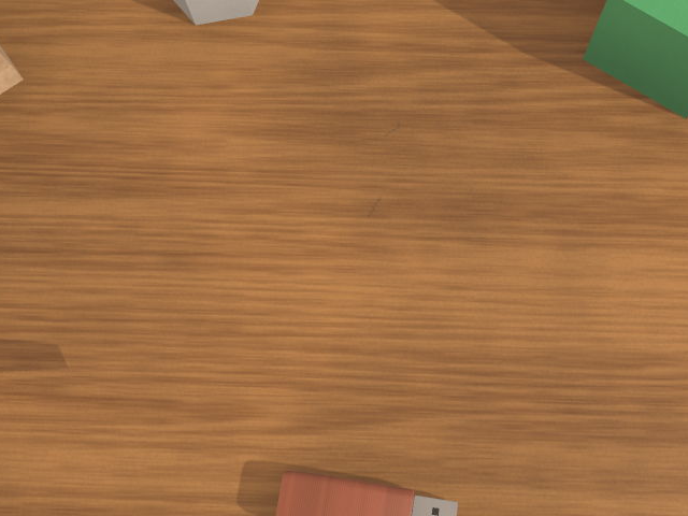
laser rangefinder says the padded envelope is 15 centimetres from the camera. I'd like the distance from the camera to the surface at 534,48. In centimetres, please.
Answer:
approximately 27.5 cm
